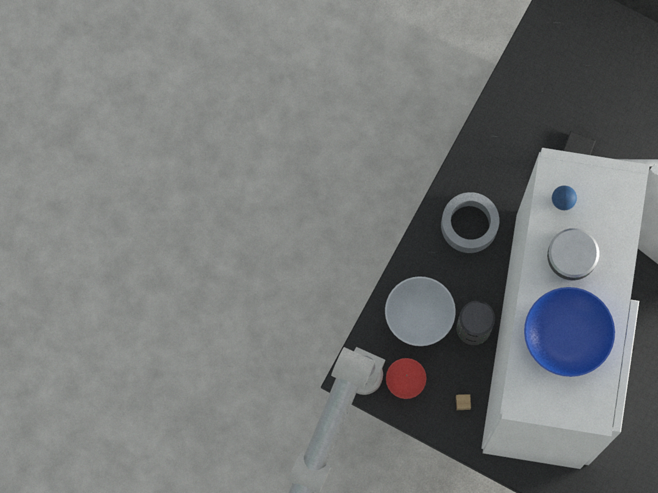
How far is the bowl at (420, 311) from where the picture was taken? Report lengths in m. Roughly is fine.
about 4.6 m
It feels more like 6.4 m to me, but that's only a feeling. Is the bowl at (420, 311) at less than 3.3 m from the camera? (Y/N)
N
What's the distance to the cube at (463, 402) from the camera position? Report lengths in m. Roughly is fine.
about 4.6 m
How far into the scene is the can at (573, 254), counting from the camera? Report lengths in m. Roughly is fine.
about 4.1 m
